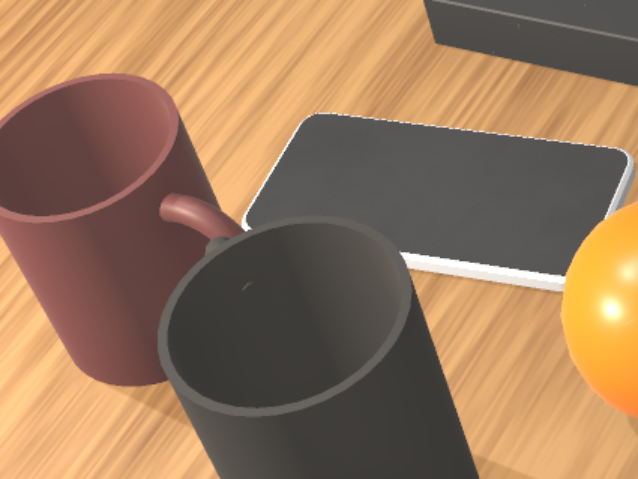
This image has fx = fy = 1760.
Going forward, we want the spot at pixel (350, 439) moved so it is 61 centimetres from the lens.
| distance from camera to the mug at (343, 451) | 50.7 centimetres |
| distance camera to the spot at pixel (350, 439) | 50.5 centimetres |
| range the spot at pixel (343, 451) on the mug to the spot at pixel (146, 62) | 33.6 centimetres |
